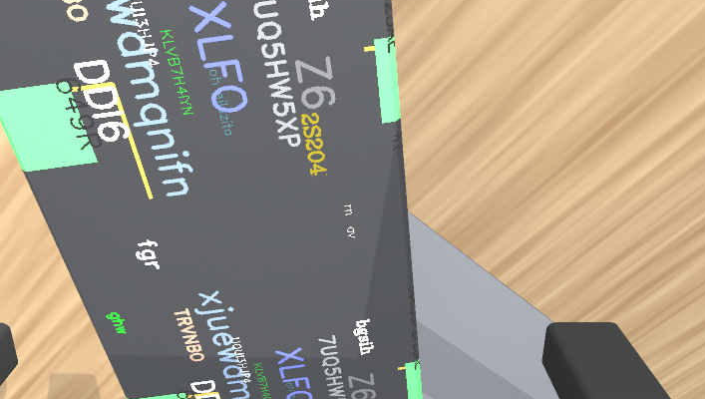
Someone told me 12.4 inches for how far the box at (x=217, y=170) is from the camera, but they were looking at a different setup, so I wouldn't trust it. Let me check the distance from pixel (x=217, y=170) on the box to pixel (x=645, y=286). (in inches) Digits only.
4.9
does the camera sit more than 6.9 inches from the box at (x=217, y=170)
no
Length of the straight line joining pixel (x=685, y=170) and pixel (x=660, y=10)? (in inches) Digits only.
1.6
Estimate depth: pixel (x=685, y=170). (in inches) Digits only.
5.4
